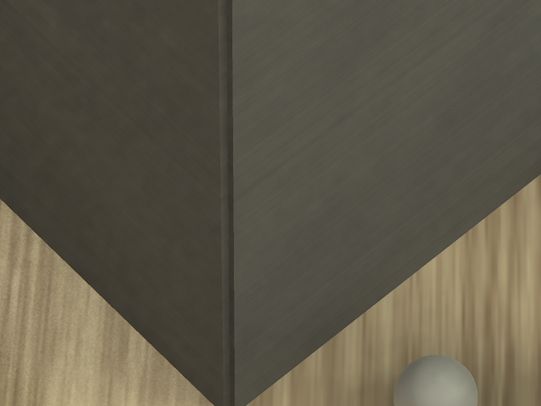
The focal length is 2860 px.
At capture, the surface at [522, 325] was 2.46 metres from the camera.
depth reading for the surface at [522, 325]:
2.46 metres
